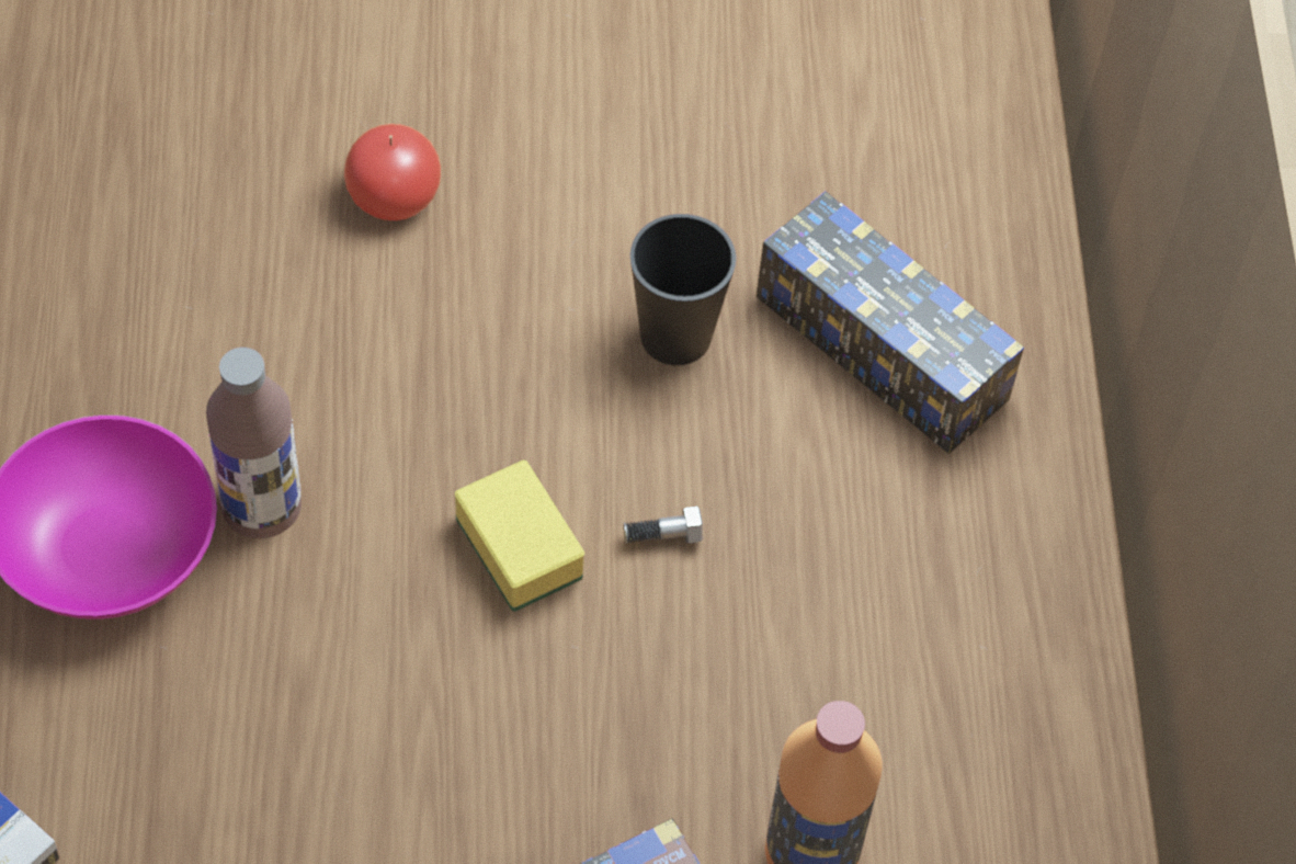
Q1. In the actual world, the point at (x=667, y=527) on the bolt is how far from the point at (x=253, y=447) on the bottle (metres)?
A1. 0.31

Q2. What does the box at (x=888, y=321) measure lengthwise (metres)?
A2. 0.21

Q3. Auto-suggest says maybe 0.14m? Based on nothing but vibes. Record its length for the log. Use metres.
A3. 0.21

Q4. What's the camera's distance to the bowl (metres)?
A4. 2.06

